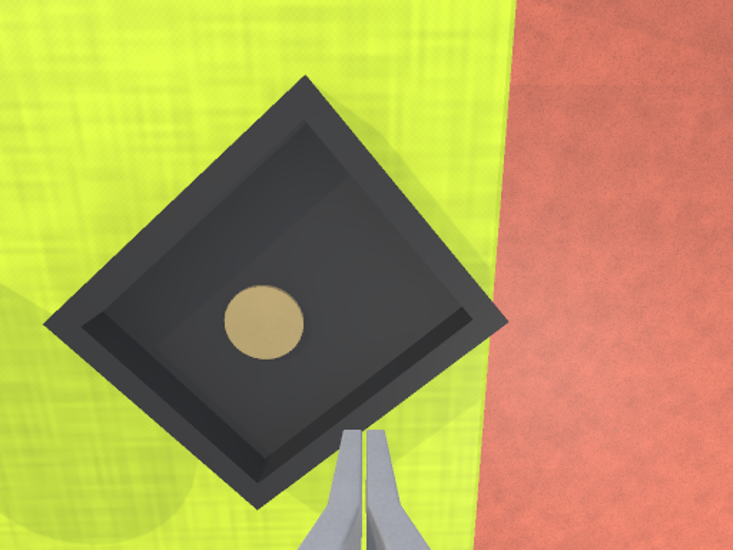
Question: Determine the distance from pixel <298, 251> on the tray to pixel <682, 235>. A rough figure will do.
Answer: A straight line from pixel <298, 251> on the tray to pixel <682, 235> would be 125 centimetres long.

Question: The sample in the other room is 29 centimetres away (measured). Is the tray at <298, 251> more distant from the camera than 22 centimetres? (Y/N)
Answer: N

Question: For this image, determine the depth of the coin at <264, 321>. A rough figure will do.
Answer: The coin at <264, 321> has a depth from the camera of 15 centimetres.

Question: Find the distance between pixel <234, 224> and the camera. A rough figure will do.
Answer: Pixel <234, 224> has a depth from the camera of 14 centimetres.

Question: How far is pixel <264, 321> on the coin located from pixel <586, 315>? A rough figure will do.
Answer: As the crow flies, pixel <264, 321> on the coin to pixel <586, 315> is 118 centimetres.

